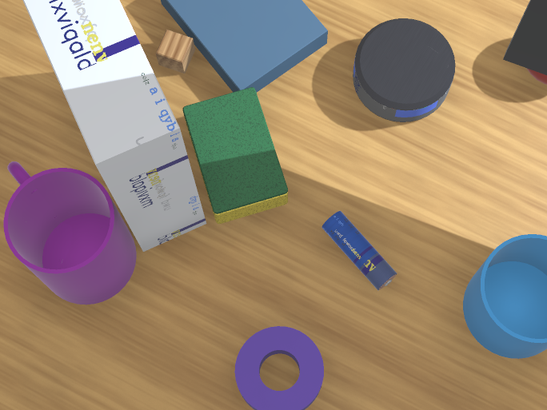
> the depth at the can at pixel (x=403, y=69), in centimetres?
83.4 centimetres
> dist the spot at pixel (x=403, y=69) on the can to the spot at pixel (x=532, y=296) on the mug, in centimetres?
21.5 centimetres
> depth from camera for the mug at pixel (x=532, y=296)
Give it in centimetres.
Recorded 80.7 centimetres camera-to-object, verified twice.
80.7 centimetres
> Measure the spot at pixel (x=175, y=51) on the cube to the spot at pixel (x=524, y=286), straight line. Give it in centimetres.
35.3 centimetres
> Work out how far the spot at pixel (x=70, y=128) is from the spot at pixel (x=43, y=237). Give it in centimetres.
10.3 centimetres
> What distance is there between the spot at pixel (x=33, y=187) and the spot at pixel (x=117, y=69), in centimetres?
14.9 centimetres
